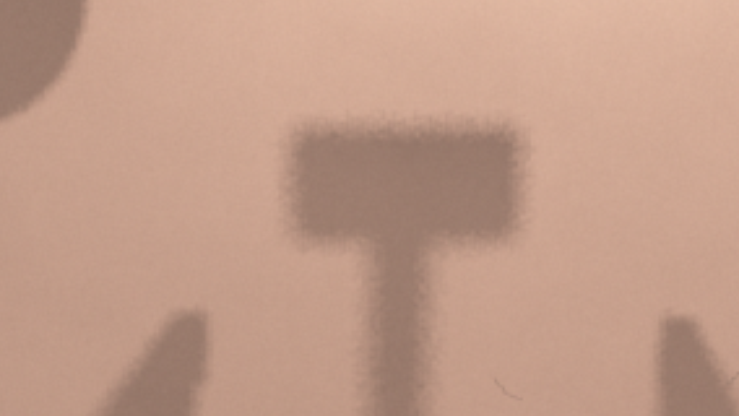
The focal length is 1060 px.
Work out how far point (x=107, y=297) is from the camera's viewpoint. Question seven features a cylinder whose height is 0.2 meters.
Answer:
About 0.281 meters
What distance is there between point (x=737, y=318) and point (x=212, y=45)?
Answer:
About 0.145 meters
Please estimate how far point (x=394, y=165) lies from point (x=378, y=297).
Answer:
About 0.036 meters
